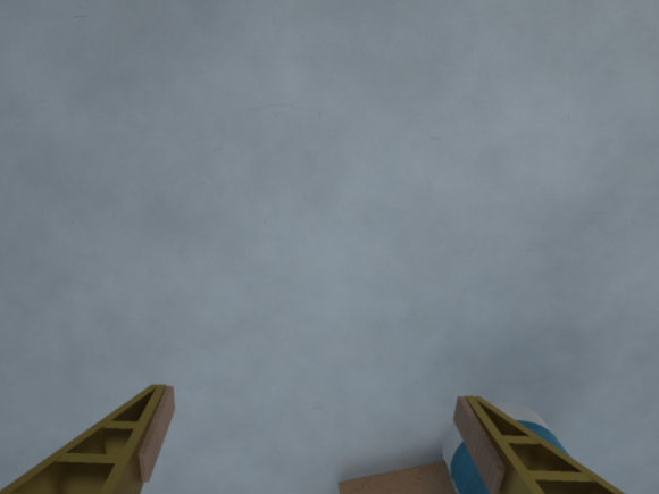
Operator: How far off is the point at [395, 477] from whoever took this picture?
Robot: Seen from the camera, the point at [395, 477] lies at a depth of 11.1in.
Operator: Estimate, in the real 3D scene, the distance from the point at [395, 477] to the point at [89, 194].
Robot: The vector from the point at [395, 477] to the point at [89, 194] has a length of 9.7in.
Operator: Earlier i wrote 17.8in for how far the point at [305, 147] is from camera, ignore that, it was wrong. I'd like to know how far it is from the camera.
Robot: The z-distance from the camera to the point at [305, 147] is 8.3in.
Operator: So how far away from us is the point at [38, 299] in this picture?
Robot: Measured from the camera, the point at [38, 299] is 8.8in away.
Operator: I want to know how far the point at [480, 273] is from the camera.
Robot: The distance between the lens and the point at [480, 273] is 9.5in.
